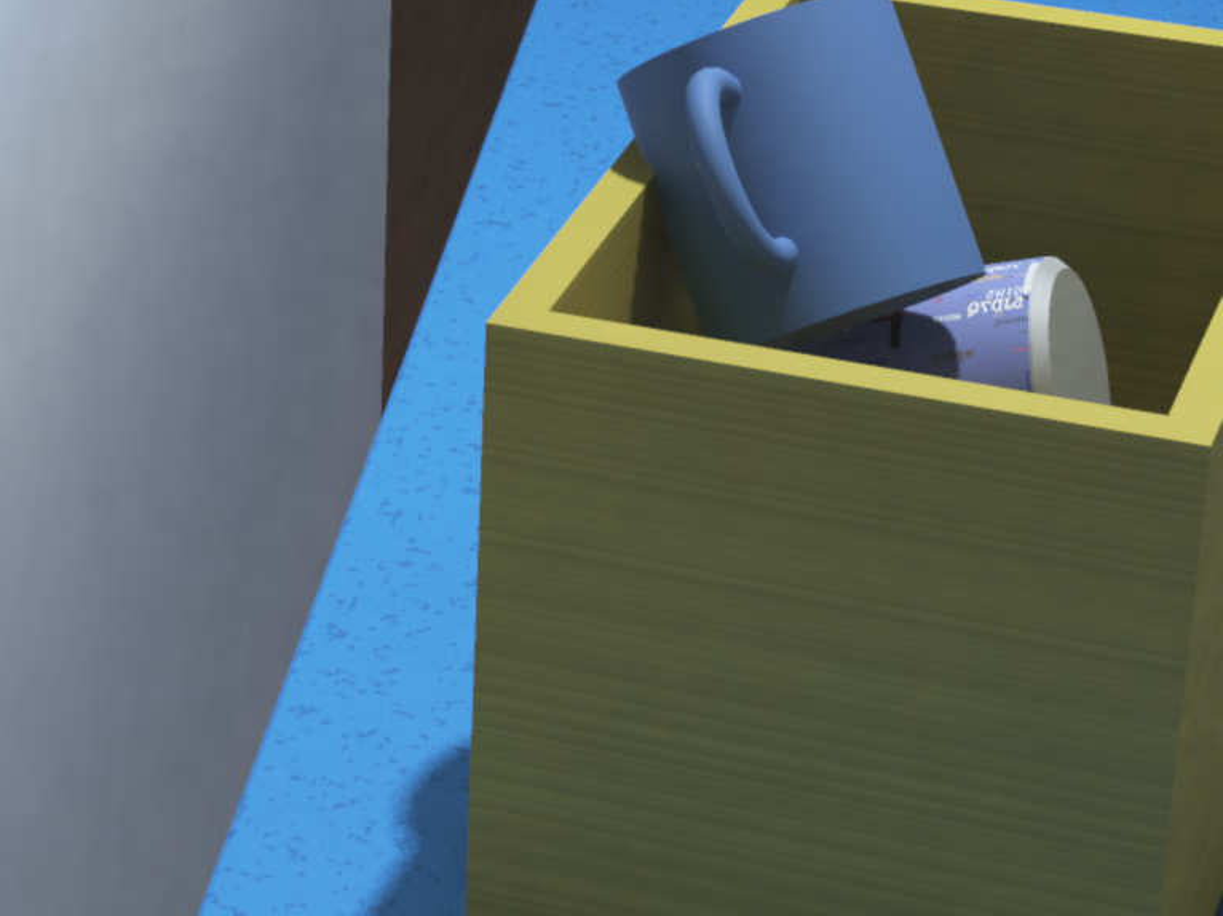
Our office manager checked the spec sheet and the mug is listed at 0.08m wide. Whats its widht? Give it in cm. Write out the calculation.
Real size ≈ 8.0 cm (as stated)
Answer: 8.0 cm
